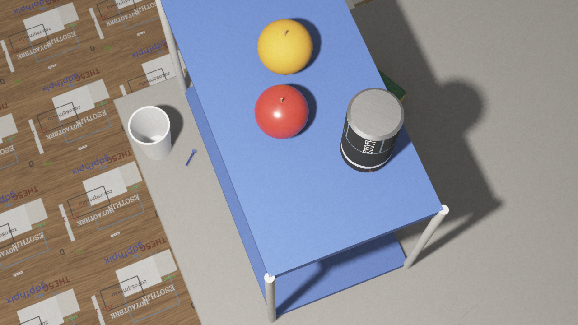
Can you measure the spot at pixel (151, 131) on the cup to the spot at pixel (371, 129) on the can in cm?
55.8 cm
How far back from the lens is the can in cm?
94.9 cm
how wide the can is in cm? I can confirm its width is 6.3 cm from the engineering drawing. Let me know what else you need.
6.3 cm
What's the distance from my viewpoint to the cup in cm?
139.3 cm
